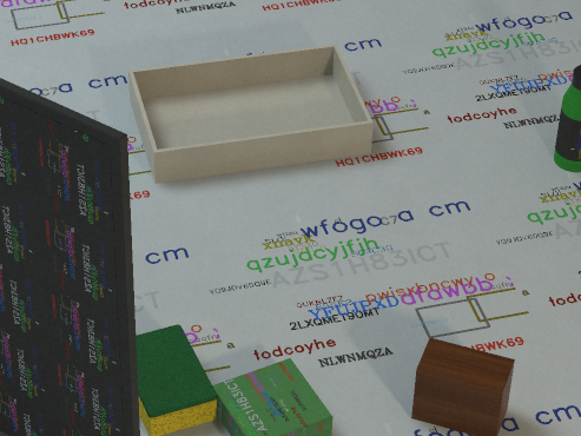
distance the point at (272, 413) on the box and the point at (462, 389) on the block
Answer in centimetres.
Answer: about 16.8 centimeters
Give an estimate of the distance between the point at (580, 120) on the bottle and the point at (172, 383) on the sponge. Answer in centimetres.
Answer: about 53.5 centimeters
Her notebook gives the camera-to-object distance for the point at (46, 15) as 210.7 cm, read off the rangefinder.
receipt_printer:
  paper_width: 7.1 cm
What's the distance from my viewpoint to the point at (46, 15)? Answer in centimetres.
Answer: 210.7 centimeters
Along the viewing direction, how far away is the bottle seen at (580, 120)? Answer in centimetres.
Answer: about 187 centimeters
